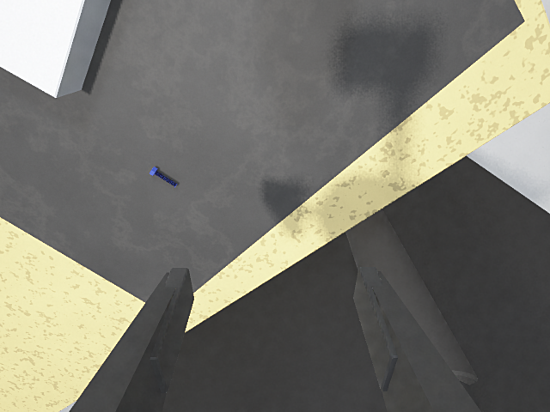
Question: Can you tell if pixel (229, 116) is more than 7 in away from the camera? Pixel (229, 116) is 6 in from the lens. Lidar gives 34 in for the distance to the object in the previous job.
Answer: no

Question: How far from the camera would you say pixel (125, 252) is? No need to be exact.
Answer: about 8 in

